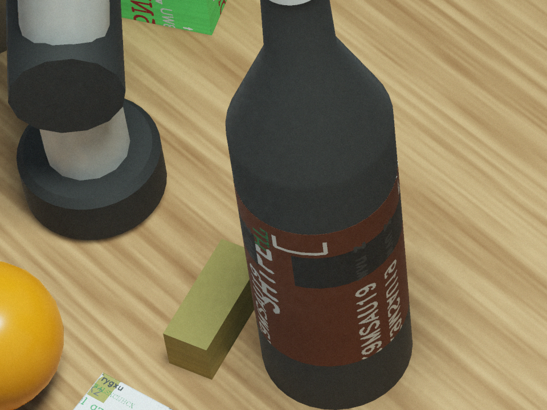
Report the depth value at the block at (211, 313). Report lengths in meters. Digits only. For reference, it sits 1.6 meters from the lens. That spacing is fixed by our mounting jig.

1.6

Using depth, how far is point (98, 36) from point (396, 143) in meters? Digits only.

0.23

